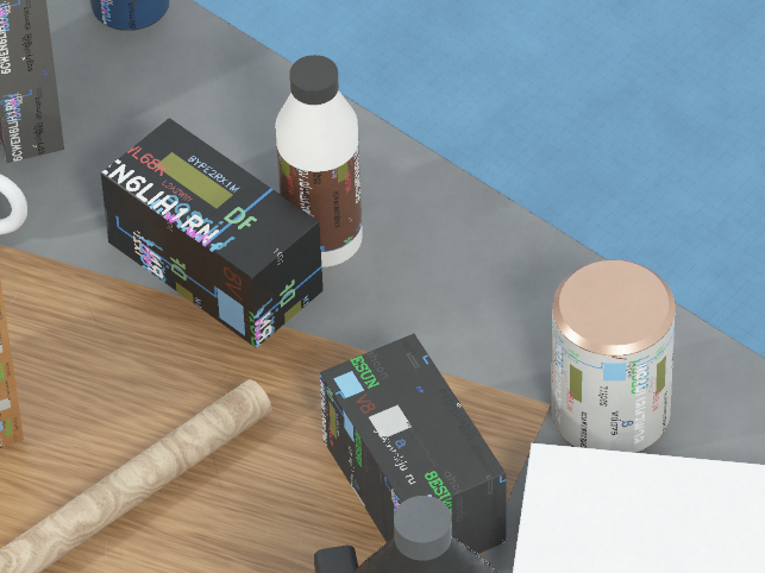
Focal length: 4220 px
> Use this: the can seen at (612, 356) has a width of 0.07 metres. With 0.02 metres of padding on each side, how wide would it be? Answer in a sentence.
It works out to 0.11 metres.
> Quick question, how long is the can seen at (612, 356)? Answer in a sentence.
It's 0.12 metres long.
